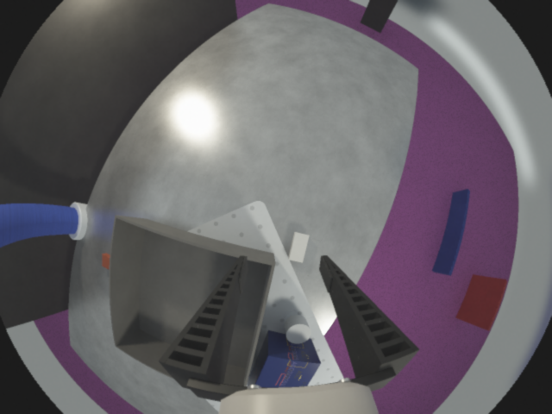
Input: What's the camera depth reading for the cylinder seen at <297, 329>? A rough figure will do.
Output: 23 cm
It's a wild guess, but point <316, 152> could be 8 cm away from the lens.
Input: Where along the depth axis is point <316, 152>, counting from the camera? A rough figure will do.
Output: 30 cm
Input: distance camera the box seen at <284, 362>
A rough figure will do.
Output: 19 cm
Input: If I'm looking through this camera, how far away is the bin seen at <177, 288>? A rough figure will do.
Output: 26 cm
